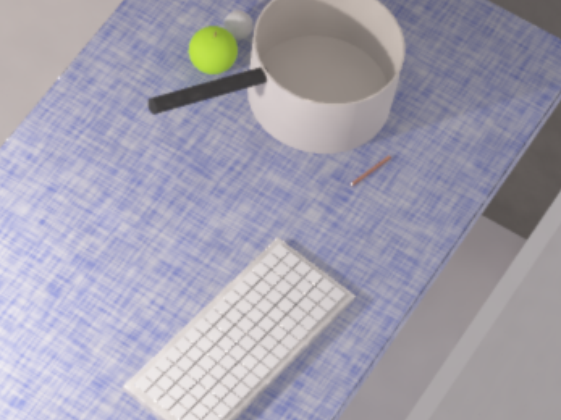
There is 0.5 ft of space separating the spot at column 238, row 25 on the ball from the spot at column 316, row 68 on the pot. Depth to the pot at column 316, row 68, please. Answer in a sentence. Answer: The depth at the pot at column 316, row 68 is 16.5 ft.
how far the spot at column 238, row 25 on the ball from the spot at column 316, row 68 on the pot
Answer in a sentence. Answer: As the crow flies, the spot at column 238, row 25 on the ball to the spot at column 316, row 68 on the pot is 0.5 ft.
